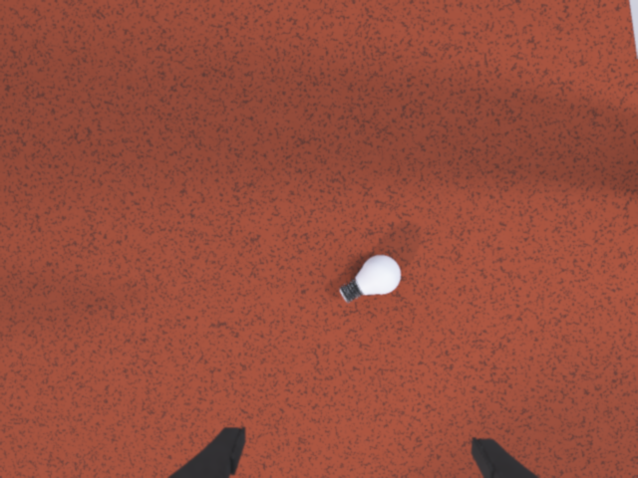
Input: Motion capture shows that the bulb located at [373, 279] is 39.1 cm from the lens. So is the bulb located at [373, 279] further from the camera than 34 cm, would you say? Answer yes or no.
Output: Yes.
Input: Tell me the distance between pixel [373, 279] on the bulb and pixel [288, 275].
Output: Straight line: 8.1 cm.
